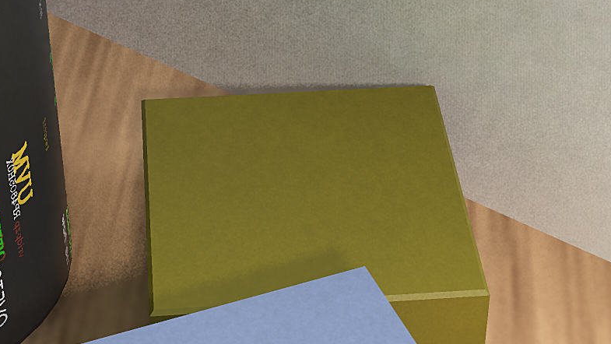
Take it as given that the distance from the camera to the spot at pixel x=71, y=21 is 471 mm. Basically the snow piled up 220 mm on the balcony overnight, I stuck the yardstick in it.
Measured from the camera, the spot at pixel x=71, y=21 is 471 mm away.
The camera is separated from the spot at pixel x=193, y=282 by 335 mm.
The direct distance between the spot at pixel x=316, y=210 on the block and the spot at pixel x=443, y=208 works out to 26 mm.
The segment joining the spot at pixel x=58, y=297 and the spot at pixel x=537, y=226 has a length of 113 mm.
